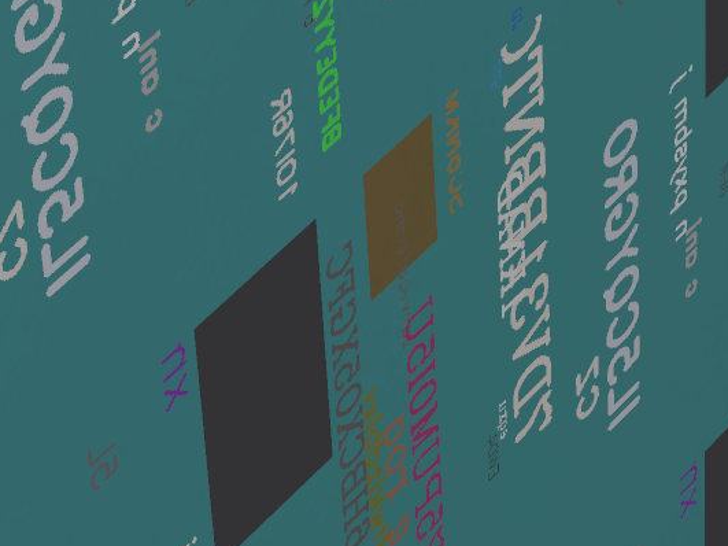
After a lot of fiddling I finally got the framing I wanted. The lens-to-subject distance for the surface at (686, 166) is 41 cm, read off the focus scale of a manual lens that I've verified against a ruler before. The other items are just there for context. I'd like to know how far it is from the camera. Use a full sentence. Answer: Seen from the camera, the surface at (686, 166) lies at a depth of 41 cm.
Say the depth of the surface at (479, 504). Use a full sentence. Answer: The depth at the surface at (479, 504) is 40.3 cm.
